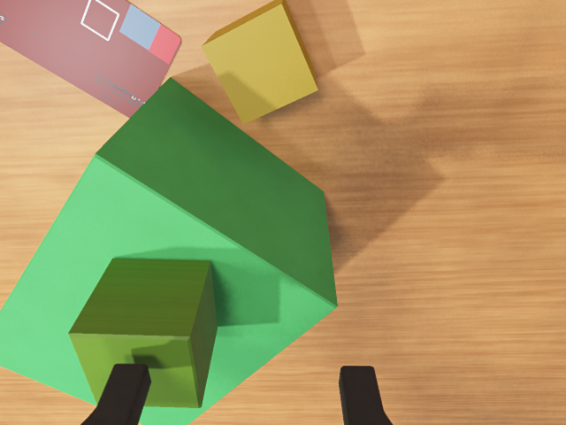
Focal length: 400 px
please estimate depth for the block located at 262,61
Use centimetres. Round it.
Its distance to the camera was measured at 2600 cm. 2600 cm can't be right. It looks like about 17 cm.
